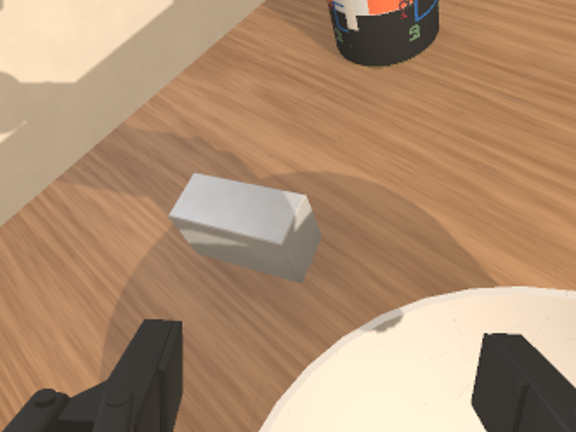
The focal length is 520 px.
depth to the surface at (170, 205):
35cm
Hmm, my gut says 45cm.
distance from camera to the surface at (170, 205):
35cm
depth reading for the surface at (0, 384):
31cm
